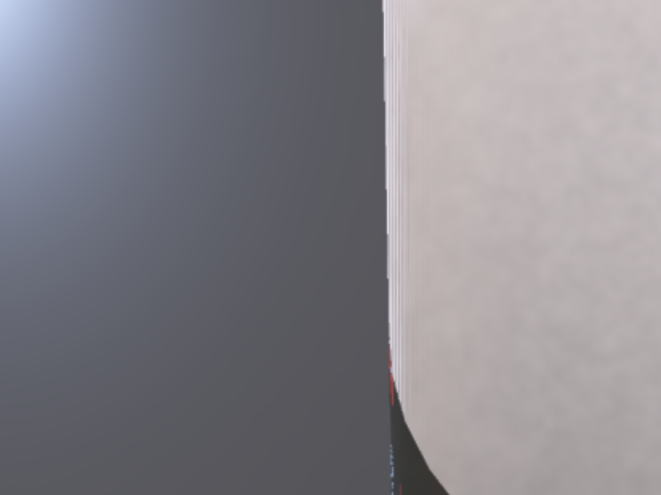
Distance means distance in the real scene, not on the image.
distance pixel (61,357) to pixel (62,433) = 1.9 centimetres
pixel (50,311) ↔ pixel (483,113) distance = 28.5 centimetres
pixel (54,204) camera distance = 52 centimetres
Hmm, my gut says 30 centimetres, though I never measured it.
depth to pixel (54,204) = 52 centimetres
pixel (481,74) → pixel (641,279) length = 2.6 centimetres
